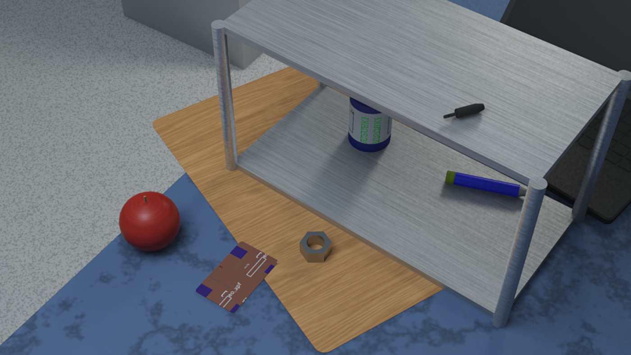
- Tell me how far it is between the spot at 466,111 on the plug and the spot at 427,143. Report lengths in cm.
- 28.4 cm
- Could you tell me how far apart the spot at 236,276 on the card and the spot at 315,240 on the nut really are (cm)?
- 10 cm
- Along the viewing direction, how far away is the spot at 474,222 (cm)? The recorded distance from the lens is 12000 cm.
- That 12000 cm doesn't fit this picture. I'd estimate 102.1 cm.
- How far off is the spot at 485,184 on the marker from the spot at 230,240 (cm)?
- 31.1 cm
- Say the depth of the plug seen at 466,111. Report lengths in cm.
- 82.9 cm
